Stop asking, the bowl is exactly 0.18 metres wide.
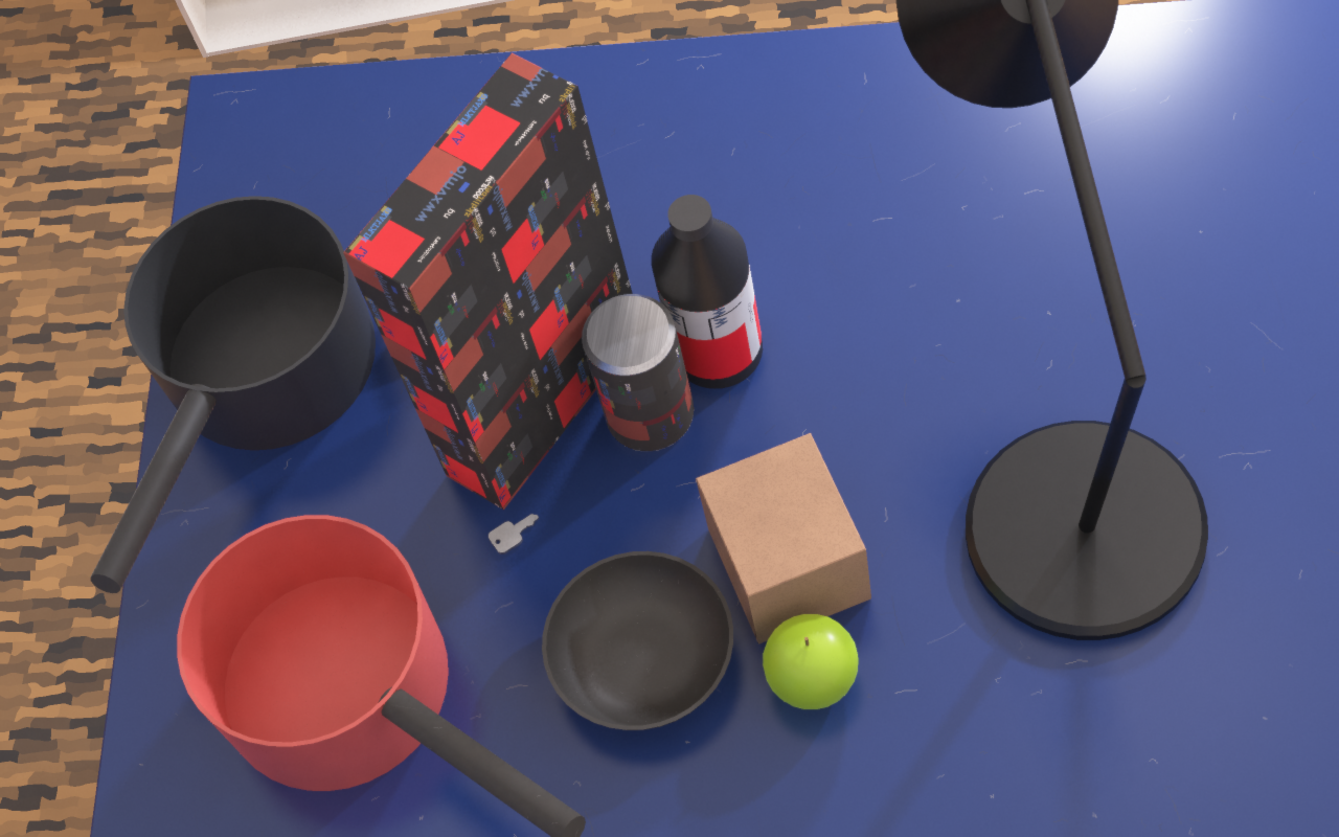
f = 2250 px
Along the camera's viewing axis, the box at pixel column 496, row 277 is 2 metres out.
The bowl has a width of 0.18 metres.
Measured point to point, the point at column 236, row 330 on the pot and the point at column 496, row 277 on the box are 0.49 metres apart.
